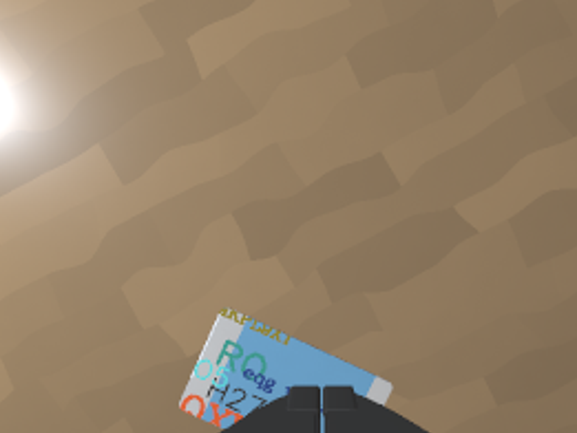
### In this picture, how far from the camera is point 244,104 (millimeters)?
around 203 mm

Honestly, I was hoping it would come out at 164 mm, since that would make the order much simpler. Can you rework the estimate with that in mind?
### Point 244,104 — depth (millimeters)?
around 203 mm

